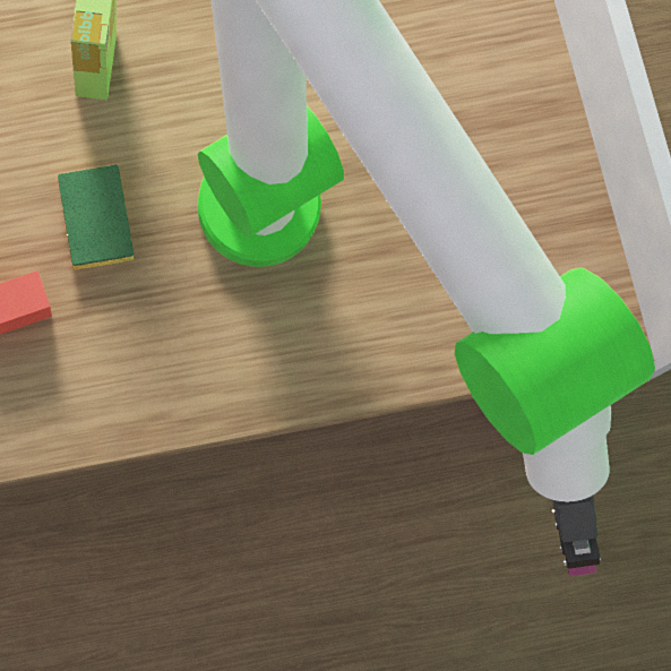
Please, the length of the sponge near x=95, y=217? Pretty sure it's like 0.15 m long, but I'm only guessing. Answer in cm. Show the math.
Depth ≈ 180.0 cm
Edge pixels: (88, 170), (103, 263)
Apparent size = √((103 − 88)² + (263 − 170)²) = 94 px
Focal length ≈ 1620 px
Real size = depth × apparent size ÷ focal length = 180.0 × 94 ÷ 1620 = 10.4 cm
